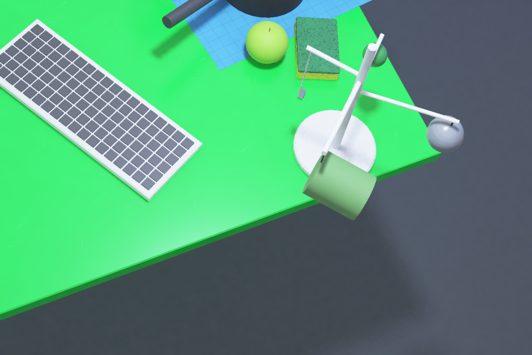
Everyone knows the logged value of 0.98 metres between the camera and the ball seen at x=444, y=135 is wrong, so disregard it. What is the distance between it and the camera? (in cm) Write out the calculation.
Physical span ≈ 5.4 cm
Opposite edges: (426, 132), (462, 140)
Span in pixels = √((462 − 426)² + (140 − 132)²) = 37 px
Focal length ≈ 1000 px
Distance = focal length × physical span / span in pixels = 1000 × 5.4 / 37 = 145.9 cm
